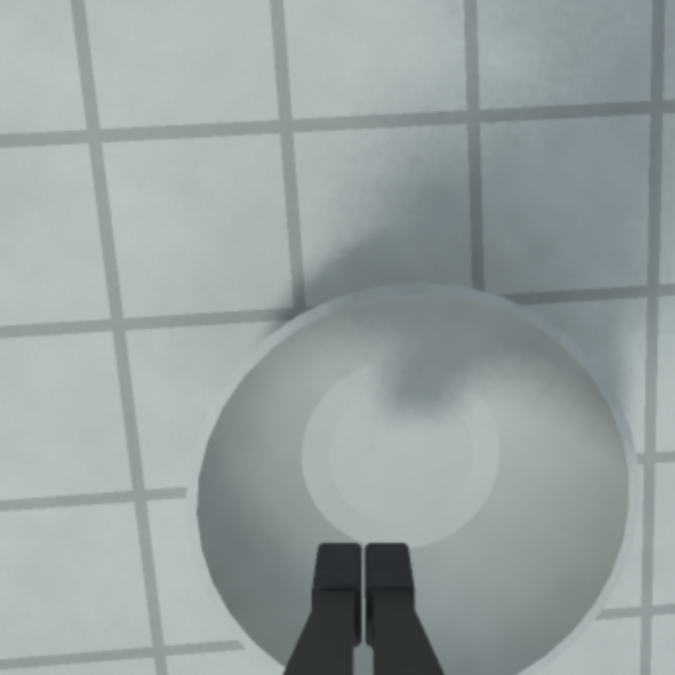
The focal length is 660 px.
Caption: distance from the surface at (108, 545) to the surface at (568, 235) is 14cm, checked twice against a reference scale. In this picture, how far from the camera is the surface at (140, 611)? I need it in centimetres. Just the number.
17.7
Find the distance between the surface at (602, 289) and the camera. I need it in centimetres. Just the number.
16.3
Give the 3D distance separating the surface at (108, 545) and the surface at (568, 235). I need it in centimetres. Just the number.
14
